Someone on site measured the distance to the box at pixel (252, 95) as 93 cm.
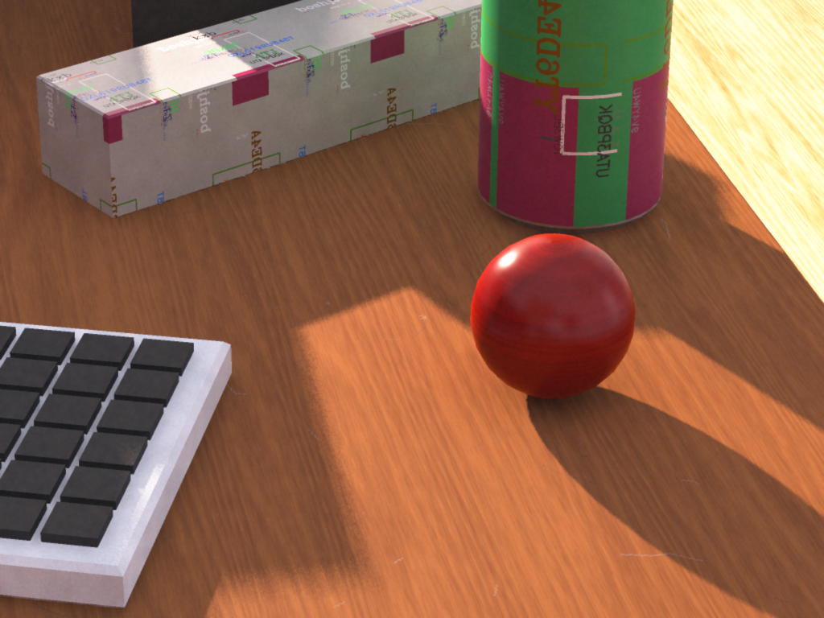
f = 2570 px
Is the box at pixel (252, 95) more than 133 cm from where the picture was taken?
no

